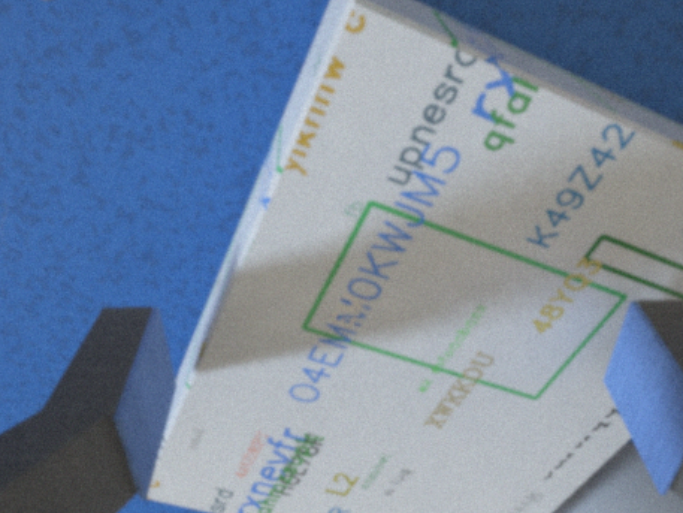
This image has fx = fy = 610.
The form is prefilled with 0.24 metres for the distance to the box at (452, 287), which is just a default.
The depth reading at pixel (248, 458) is 0.126 metres.
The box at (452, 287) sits 0.103 metres from the camera.
